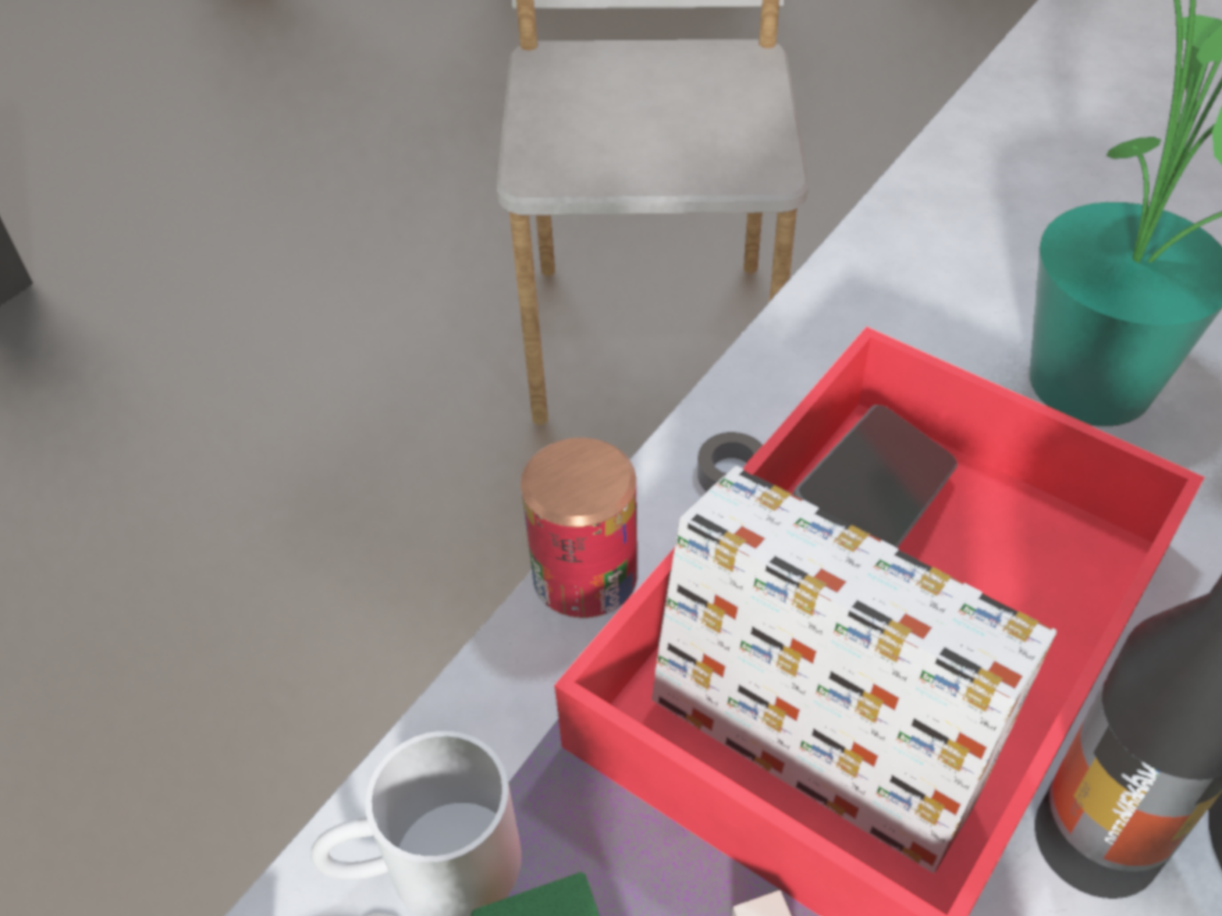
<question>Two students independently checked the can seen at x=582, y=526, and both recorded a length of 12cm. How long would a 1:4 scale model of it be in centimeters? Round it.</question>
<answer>3cm</answer>
